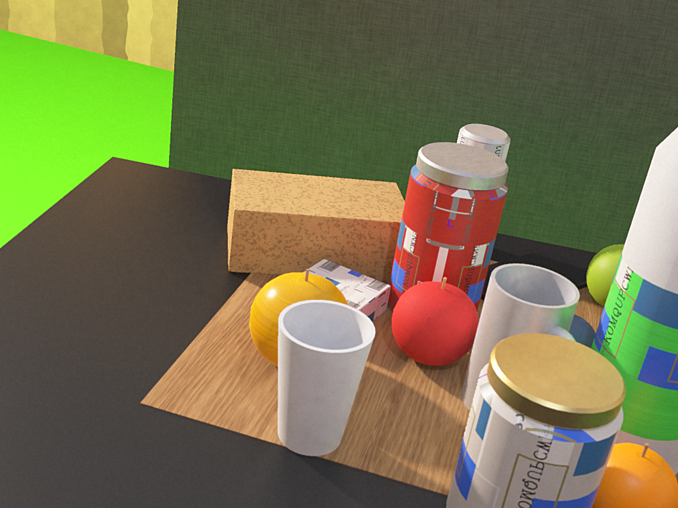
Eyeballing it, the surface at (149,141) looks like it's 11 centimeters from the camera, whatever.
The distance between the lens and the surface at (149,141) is 298 centimeters.
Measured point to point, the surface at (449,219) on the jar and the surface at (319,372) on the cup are 22 centimeters apart.
